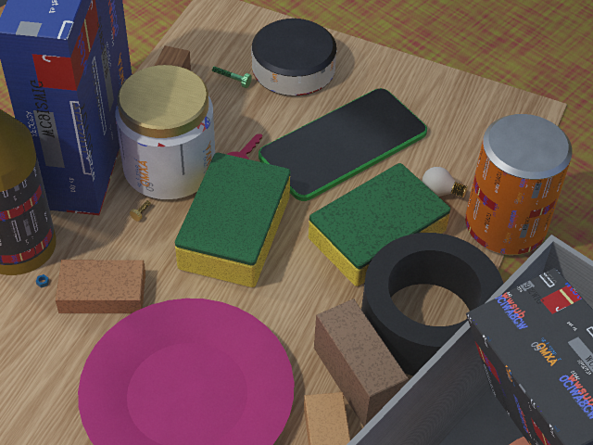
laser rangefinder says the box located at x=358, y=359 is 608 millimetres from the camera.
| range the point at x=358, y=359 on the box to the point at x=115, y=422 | 142 millimetres. |
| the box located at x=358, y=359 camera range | 608 millimetres. |
